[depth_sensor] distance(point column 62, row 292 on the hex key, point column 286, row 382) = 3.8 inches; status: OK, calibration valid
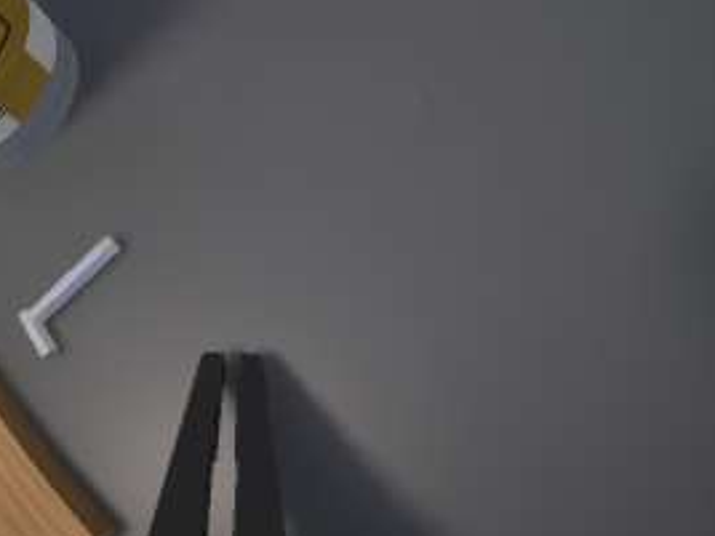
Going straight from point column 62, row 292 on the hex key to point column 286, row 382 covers 3.8 inches.
